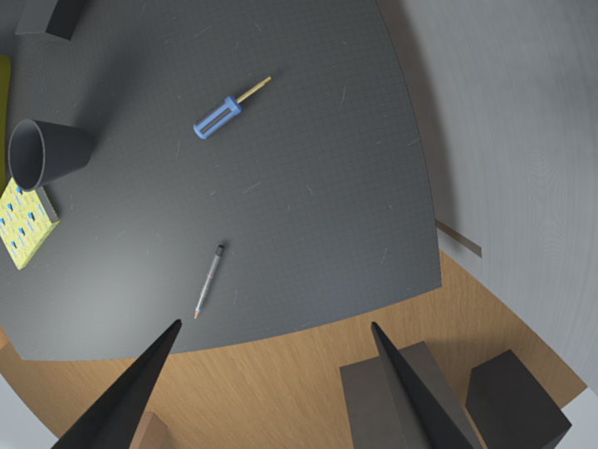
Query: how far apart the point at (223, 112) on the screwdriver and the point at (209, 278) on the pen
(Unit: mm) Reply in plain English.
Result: The Euclidean distance from the point at (223, 112) on the screwdriver to the point at (209, 278) on the pen measures 209 mm.
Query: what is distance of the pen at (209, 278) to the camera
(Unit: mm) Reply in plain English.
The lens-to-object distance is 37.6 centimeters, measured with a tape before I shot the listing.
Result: The pen at (209, 278) is at a depth of 376 mm.
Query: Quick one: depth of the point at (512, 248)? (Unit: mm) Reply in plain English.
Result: The camera sees the point at (512, 248) at a depth of 280 mm.
